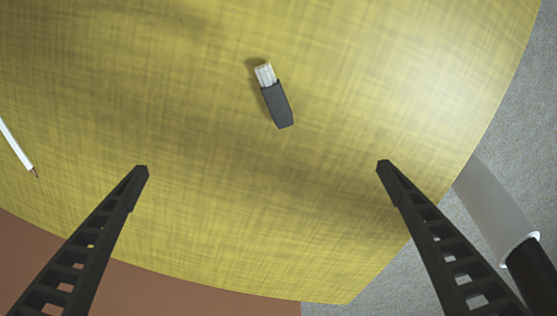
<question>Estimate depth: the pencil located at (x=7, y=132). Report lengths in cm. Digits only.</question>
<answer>22.4</answer>
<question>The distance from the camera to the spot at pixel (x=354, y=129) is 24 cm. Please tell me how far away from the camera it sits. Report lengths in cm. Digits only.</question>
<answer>24</answer>
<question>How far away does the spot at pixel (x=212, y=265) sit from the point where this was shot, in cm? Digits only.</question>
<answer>34.7</answer>
